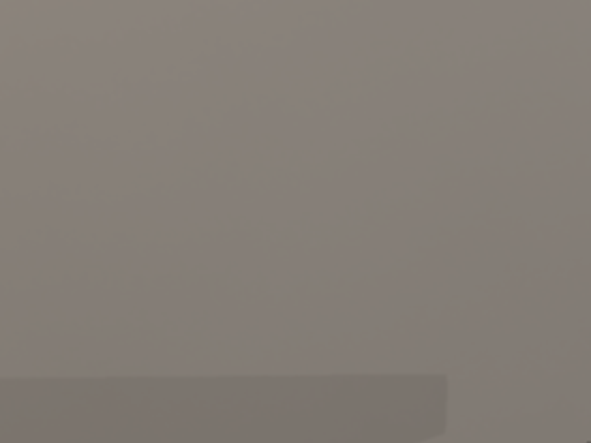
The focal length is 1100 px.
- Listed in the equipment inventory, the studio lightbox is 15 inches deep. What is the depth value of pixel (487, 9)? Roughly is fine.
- The depth is 4 inches.
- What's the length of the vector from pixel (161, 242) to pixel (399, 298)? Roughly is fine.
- Around 1 inch, point to point.
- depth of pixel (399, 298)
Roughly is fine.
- Maybe 5 inches.
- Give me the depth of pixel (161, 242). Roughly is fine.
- I'd estimate 5 inches.
